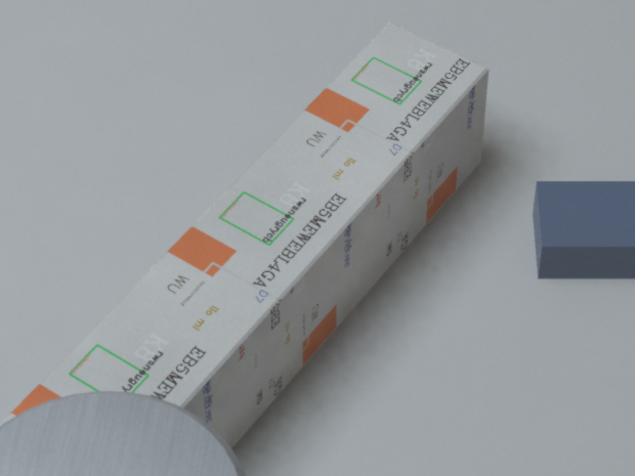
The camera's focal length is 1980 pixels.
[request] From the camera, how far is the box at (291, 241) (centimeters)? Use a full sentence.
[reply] The z-distance from the camera to the box at (291, 241) is 56.3 centimetres.
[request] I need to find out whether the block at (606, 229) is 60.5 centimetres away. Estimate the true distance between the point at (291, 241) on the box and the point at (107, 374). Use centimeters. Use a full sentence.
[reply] Between the point at (291, 241) on the box and the point at (107, 374), the distance is 6.7 centimetres.
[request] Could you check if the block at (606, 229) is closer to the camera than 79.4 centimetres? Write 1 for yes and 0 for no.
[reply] 1
